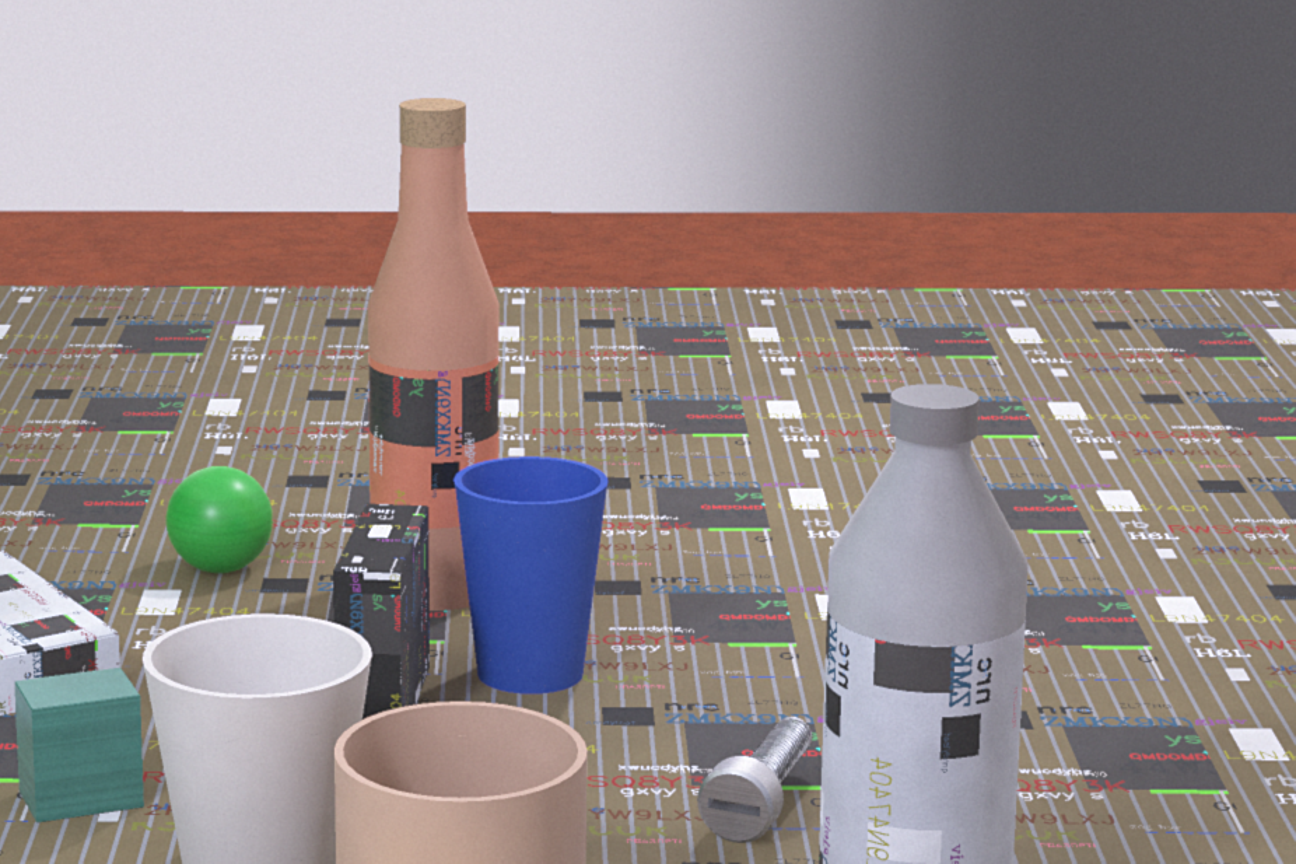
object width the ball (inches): 1.9
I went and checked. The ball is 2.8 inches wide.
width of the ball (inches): 2.8
